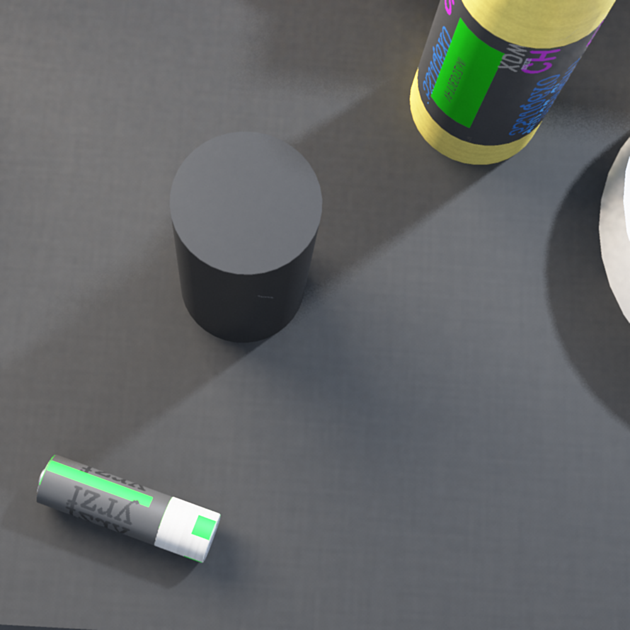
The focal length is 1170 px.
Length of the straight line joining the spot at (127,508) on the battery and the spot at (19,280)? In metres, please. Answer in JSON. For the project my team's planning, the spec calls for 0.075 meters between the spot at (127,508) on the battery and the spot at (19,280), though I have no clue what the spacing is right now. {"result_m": 0.08}
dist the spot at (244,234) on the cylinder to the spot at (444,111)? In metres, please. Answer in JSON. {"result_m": 0.092}
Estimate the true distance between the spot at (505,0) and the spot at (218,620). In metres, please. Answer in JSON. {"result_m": 0.184}
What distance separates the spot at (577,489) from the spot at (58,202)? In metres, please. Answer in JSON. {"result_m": 0.179}
